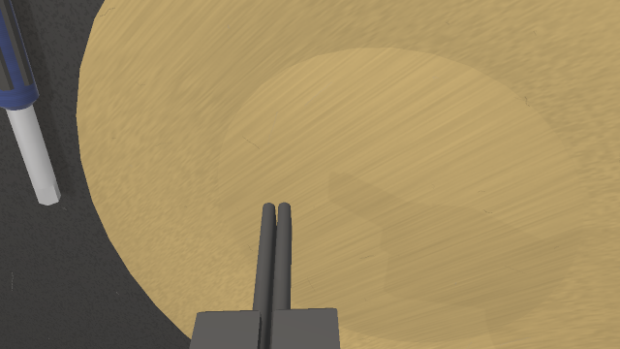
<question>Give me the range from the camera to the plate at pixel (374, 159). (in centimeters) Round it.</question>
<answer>about 15 cm</answer>
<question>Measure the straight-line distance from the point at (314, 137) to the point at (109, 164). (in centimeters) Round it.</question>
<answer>about 8 cm</answer>
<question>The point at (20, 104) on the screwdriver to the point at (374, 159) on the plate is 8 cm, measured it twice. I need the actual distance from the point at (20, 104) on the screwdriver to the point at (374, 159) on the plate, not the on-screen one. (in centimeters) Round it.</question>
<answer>8 cm</answer>
